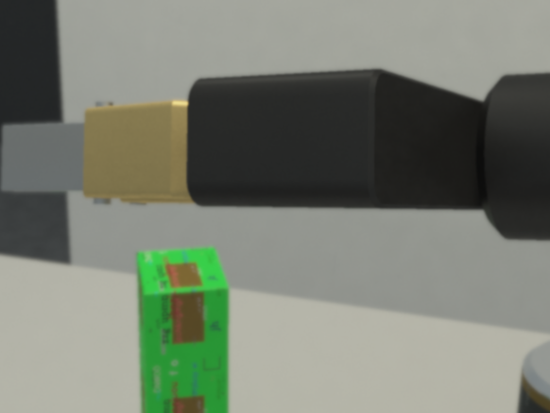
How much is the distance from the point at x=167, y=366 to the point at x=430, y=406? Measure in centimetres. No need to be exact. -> I get 27 cm.
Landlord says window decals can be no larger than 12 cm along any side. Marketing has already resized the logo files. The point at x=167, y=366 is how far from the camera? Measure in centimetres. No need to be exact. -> Close to 50 cm.
